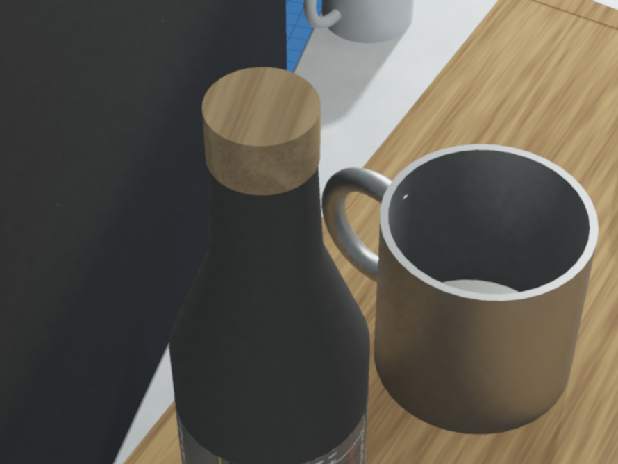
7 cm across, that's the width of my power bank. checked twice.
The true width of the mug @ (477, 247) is 9 cm.
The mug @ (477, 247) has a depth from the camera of 63 cm.
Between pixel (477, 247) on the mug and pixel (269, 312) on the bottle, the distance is 23 cm.
